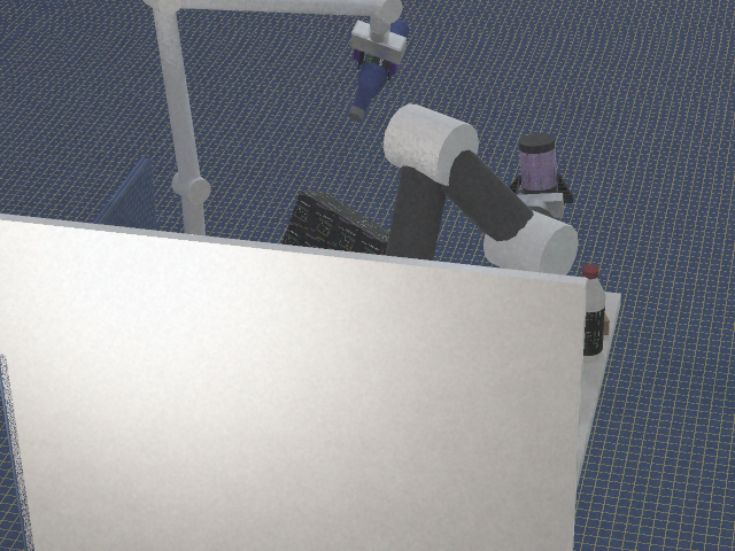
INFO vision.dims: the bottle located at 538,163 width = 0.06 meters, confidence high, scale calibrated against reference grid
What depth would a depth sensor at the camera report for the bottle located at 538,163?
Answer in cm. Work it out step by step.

Actual span = 6.0 cm (as stated)
Edges: (520, 164), (554, 162)
Apparent span = √((554 − 520)² + (164 − 162)²) = 34 px
Focal length ≈ 1810 px
Depth = focal length × actual span ÷ apparent span = 1810 × 6.0 ÷ 34 = 319.4 cm
